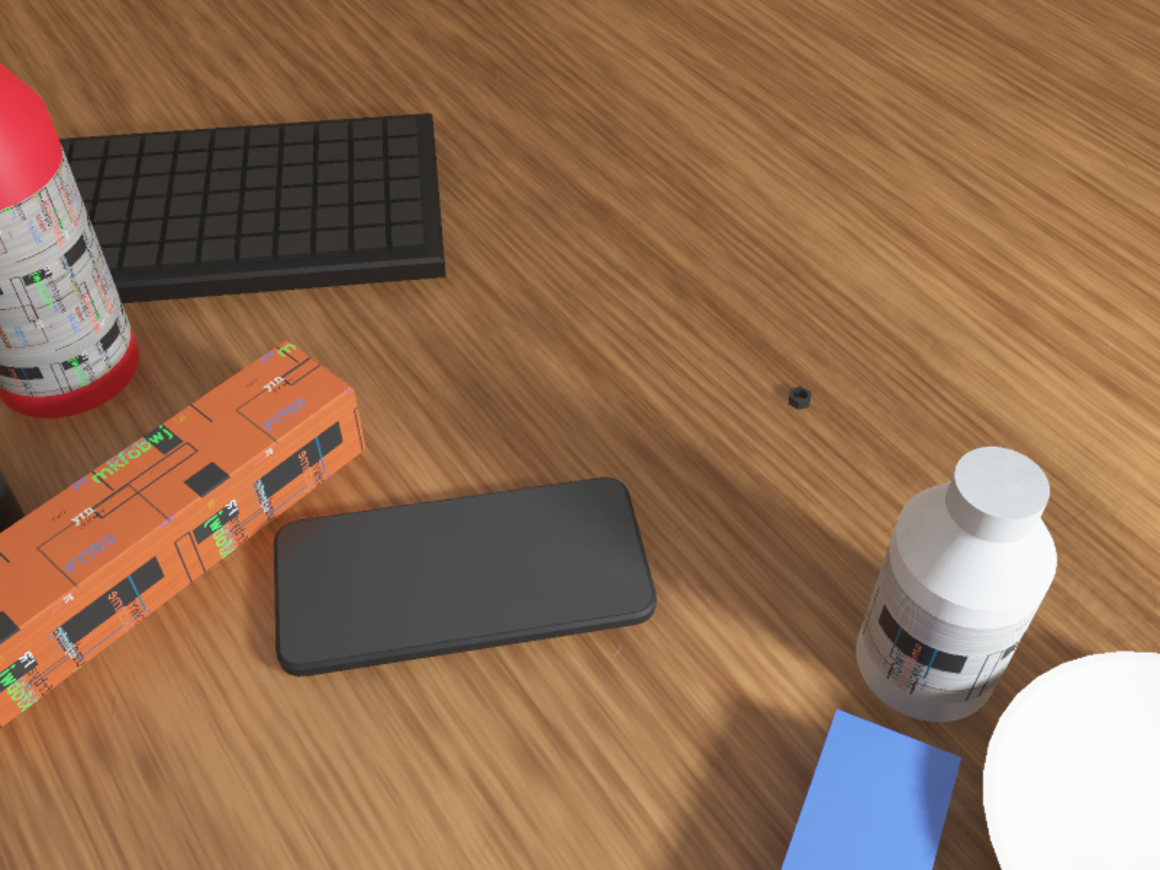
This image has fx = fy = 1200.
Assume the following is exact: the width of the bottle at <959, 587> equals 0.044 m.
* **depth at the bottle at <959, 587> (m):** 0.336
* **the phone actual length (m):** 0.127
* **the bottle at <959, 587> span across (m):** 0.044
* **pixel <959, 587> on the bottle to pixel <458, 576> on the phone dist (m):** 0.166
